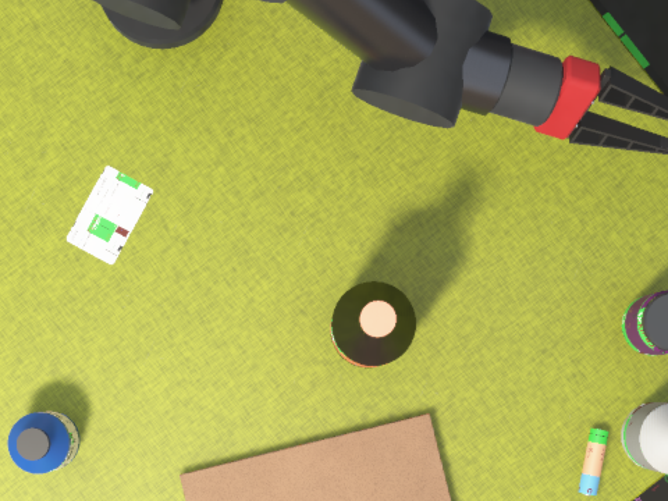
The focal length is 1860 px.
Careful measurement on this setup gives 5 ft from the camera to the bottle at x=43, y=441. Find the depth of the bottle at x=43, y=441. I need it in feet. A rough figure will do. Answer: 5
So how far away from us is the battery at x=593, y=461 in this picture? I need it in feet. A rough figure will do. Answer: 5
